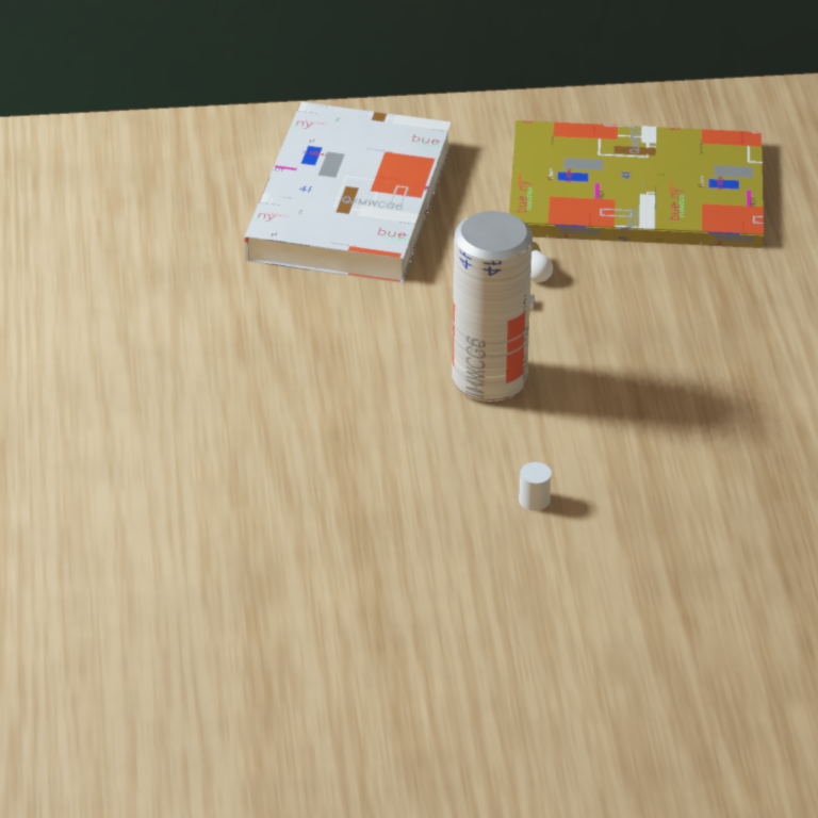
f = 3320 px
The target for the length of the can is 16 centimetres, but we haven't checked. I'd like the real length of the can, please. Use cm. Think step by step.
Distance from the camera ≈ 229.5 cm
Edge pixels: (490, 401), (493, 211)
Apparent size = √((493 - 490)² + (401 - 211)²) = 190 px
True size = distance from the camera · apparent size / focal length = 229.5 · 190 / 3320 = 13.1 cm
